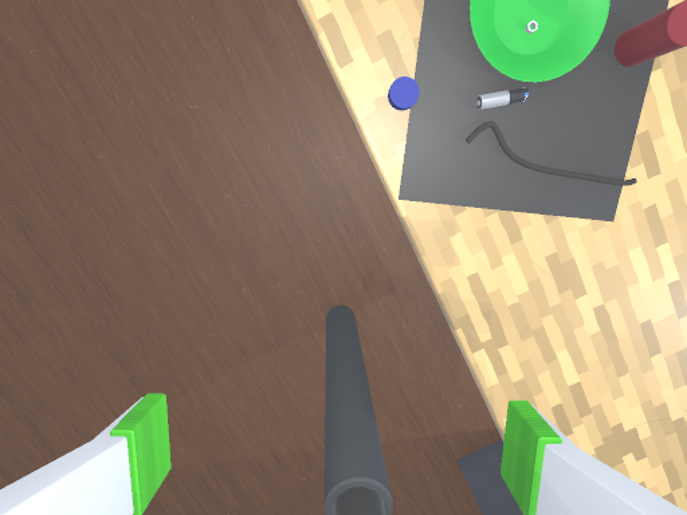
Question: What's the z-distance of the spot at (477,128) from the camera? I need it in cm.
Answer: 39.1 cm.

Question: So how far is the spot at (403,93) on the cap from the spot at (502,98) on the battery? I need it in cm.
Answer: 10.5 cm.

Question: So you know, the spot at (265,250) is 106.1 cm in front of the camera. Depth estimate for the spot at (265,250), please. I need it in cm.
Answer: 106.1 cm.

